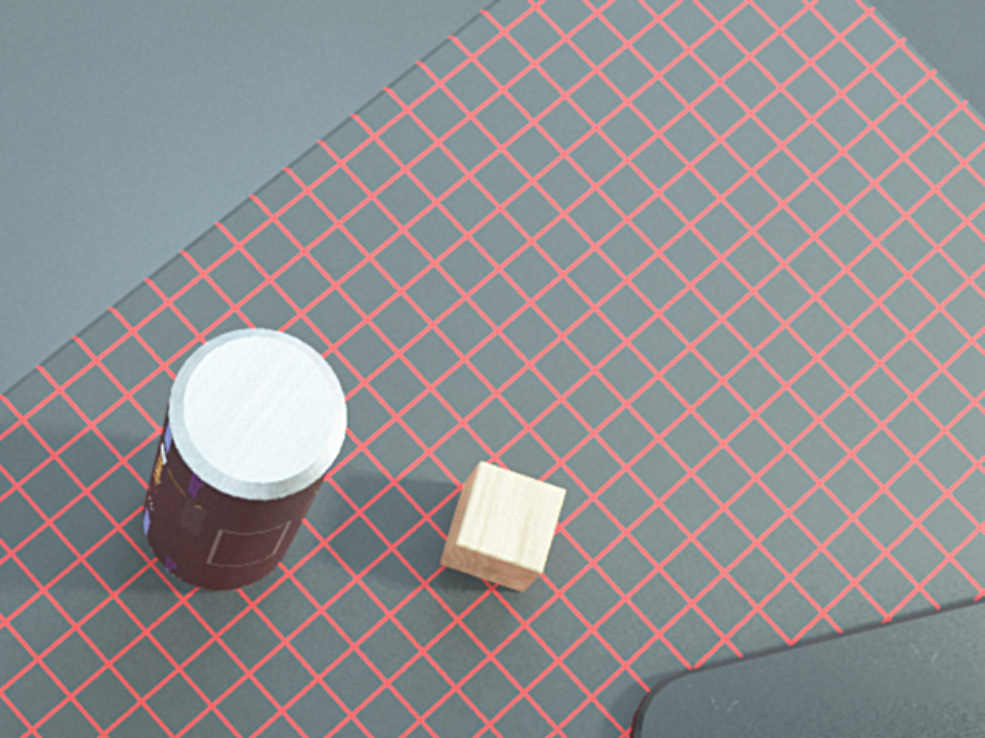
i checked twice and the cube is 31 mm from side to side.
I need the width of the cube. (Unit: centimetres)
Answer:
From what you told me, 3.1 centimeters.
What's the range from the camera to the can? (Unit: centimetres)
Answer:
The depth is 63.1 centimeters.
